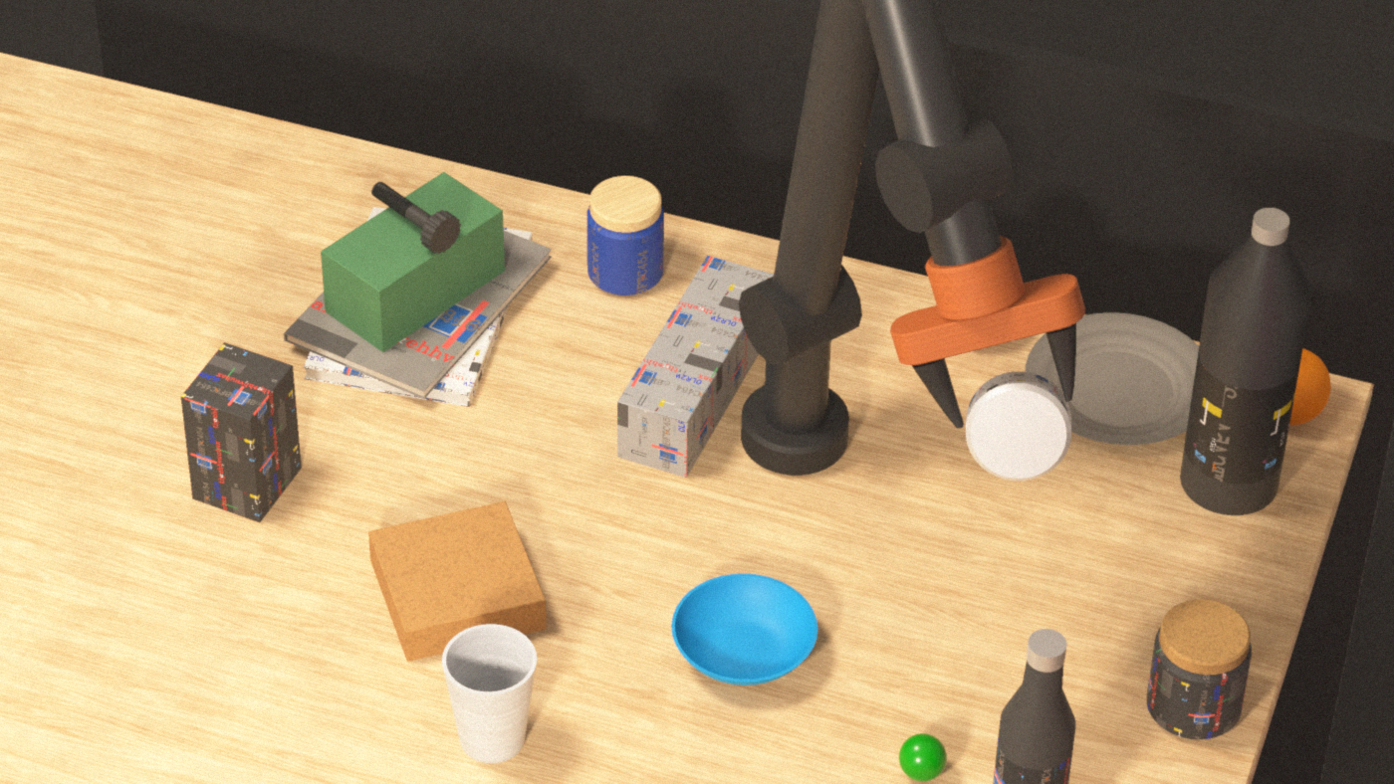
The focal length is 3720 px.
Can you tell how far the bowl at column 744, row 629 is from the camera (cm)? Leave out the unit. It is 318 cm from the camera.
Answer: 318
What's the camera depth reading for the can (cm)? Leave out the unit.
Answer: 299
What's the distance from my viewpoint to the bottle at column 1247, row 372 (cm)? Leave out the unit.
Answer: 317
